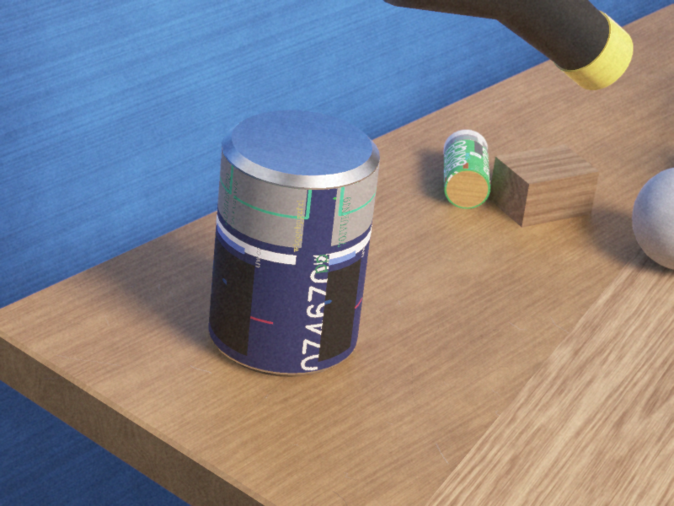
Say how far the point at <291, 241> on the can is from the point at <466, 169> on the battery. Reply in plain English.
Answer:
In the real scene, the point at <291, 241> on the can and the point at <466, 169> on the battery are separated by 218 mm, point to point.
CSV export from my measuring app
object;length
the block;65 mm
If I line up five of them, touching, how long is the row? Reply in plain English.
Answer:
Going by the figure you gave, it's 325 mm.
